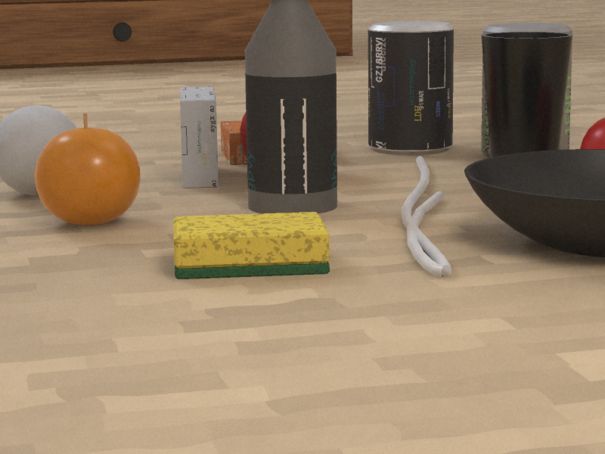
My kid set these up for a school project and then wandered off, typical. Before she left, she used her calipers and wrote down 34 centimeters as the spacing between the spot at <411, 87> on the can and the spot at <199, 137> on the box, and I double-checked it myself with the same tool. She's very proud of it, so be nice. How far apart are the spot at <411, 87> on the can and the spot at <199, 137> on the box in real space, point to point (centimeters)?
The spot at <411, 87> on the can and the spot at <199, 137> on the box are 34 centimeters apart.
